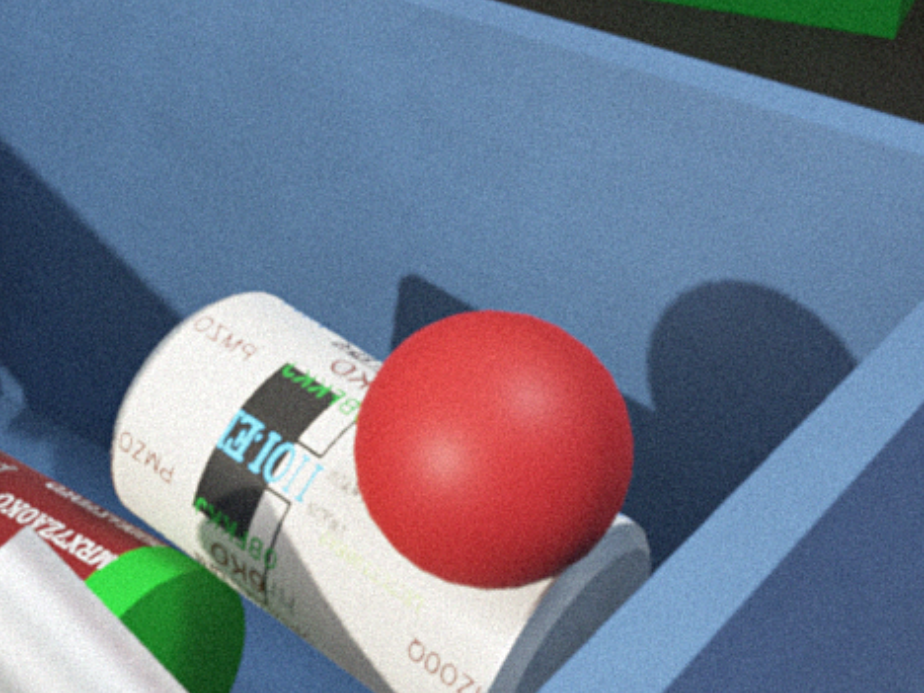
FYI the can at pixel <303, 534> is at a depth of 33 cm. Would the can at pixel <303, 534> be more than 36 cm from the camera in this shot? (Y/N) N
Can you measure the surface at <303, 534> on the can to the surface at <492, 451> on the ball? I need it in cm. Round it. It comes to 7 cm.
